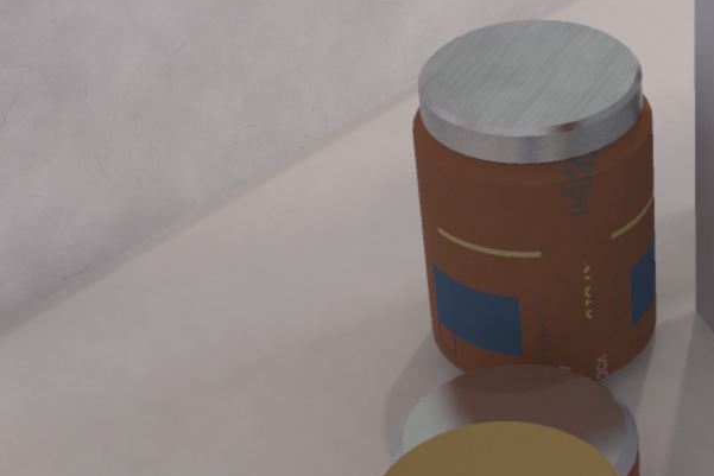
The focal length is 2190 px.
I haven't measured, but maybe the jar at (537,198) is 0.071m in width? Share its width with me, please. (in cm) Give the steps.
Distance: about 79.2 cm
Edge pixels: (420, 202), (654, 198)
Size in the image = sqrt((654 - 420)^2 + (202 - 198)^2) = 234 px
True size = distance * size in the image / focal length = 79.2 * 234 / 2190 = 8.5 cm
